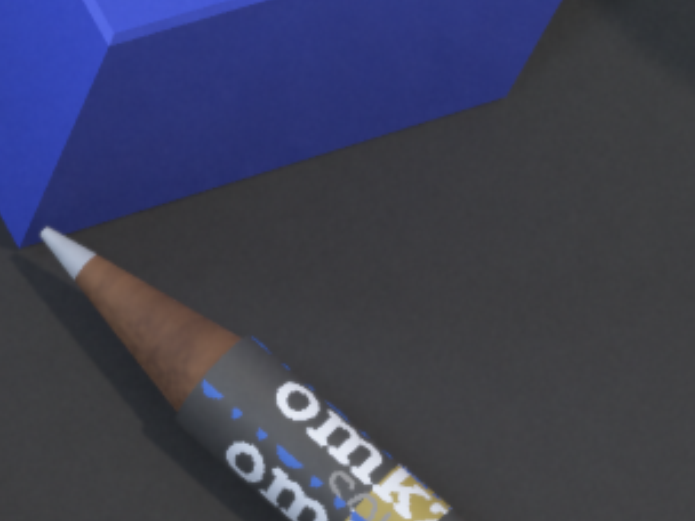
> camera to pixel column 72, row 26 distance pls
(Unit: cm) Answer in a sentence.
Pixel column 72, row 26 is at a depth of 71.4 centimetres.
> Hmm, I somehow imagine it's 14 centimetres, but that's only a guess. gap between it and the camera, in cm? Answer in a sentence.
The camera sees pixel column 72, row 26 at a depth of 71.4 centimetres.
